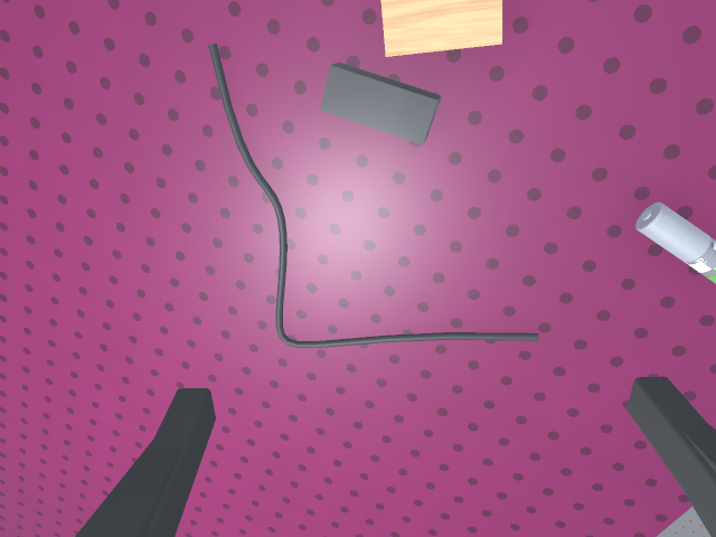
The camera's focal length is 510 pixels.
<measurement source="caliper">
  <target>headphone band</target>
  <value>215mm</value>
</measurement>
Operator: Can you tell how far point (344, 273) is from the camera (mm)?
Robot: About 408mm.
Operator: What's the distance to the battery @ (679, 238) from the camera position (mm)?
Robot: About 313mm.
